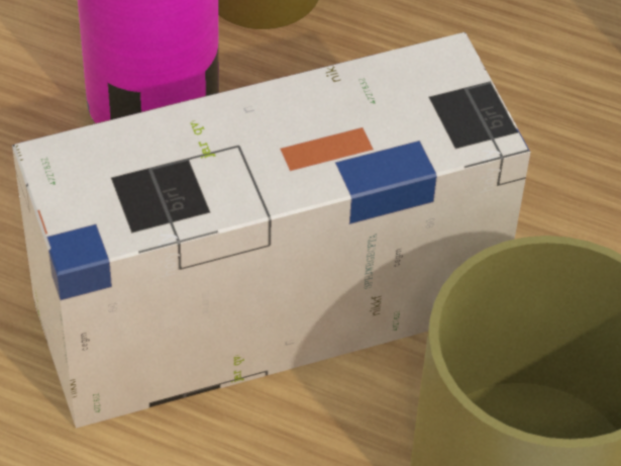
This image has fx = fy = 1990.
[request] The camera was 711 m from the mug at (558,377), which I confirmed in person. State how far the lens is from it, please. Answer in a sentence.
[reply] 711 m can't be right. It looks like about 711 mm.
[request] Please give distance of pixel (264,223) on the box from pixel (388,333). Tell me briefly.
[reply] 97 mm
